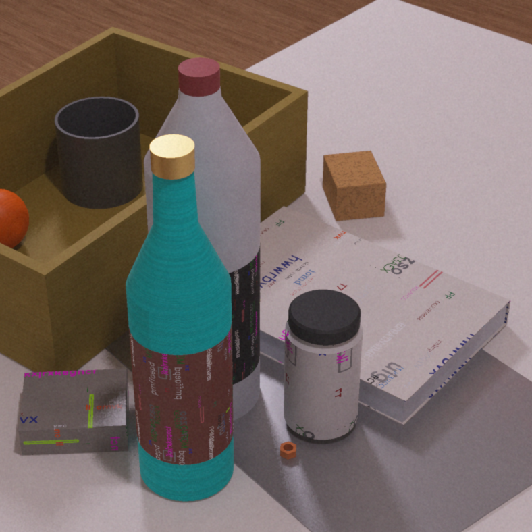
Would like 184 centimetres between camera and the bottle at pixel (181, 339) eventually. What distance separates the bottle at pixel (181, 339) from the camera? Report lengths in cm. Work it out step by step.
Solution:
Real size ~ 7.4 cm
Edges: (128, 318), (230, 316)
Size in pixels = sqrt((230 - 128)**2 + (318 - 316)**2) = 102 px
Focal length ~ 1280 px
Distance = focal length * real size / size in pixels = 1280 * 7.4 / 102 = 92.9 cm
